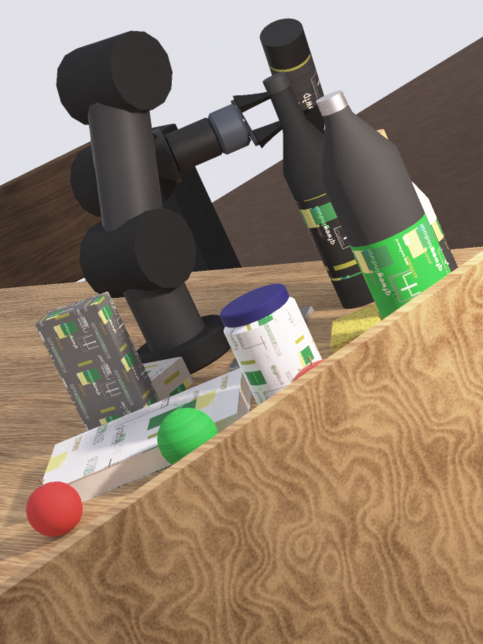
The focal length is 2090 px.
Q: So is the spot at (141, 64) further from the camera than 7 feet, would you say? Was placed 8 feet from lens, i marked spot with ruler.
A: yes
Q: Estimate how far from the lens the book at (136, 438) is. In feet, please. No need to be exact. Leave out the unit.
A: 7
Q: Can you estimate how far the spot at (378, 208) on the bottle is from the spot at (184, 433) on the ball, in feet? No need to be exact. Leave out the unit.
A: 1
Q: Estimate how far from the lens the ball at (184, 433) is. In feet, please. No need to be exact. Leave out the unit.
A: 7
